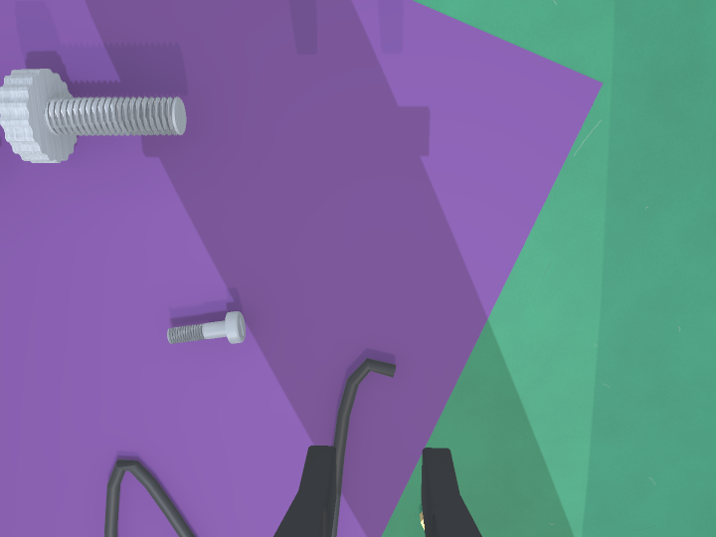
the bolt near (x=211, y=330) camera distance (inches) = 10.7
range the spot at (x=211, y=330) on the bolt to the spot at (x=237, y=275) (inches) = 1.1
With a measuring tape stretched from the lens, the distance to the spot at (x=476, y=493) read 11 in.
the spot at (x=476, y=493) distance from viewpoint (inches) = 11
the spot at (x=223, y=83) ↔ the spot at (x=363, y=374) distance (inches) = 5.5
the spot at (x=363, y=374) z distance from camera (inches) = 10.2
